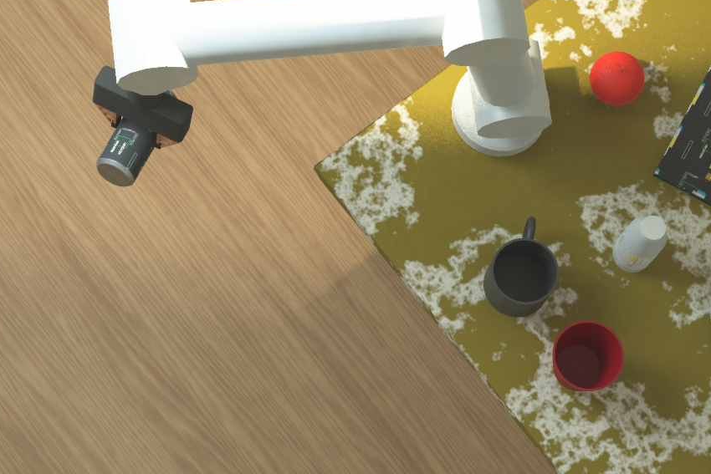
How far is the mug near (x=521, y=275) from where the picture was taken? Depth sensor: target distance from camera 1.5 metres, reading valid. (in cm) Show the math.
Depth = 150.0 cm (from the question)
Answer: 150.0 cm
